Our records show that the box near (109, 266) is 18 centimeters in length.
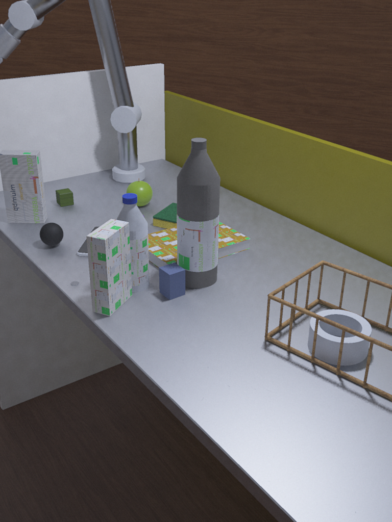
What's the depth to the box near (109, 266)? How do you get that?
Actual span = 18.0 cm (from the question)
Edge pixels: (107, 221), (111, 314)
Span in pixels = sqrt((111 - 107)^2 + (314 - 221)^2) = 93 px
Focal length ≈ 600 px
Depth = focal length * actual span / span in pixels = 600 * 18.0 / 93 = 116.1 cm
